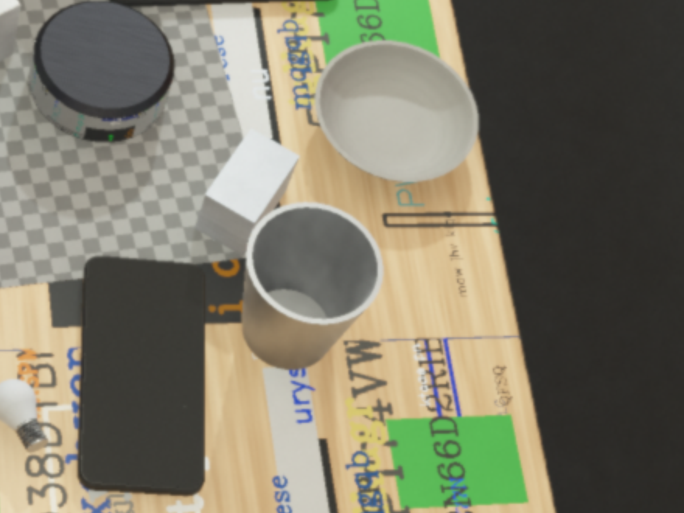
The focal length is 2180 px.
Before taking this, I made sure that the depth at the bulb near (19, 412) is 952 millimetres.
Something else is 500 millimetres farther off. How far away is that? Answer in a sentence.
That would be 1452 millimetres.
